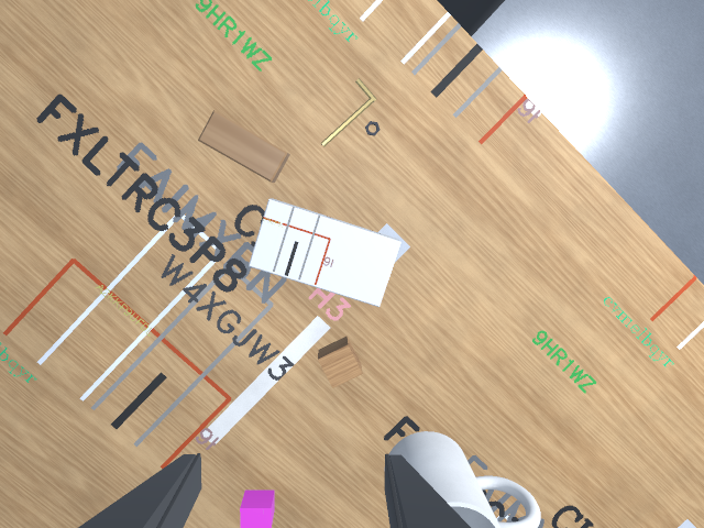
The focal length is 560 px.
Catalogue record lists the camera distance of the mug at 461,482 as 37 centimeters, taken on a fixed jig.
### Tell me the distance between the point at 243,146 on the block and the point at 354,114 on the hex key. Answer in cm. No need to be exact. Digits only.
8

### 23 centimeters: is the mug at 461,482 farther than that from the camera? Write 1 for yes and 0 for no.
1

